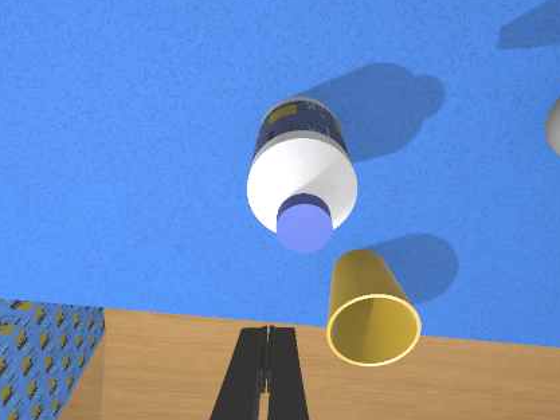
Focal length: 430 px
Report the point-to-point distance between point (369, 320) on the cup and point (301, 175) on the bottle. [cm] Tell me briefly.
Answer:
~22cm
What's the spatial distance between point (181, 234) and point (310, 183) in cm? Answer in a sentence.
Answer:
I'd say 20.9cm.
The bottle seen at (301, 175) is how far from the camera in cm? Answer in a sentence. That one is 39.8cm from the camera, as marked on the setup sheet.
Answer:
It's 39.8cm, as stated.
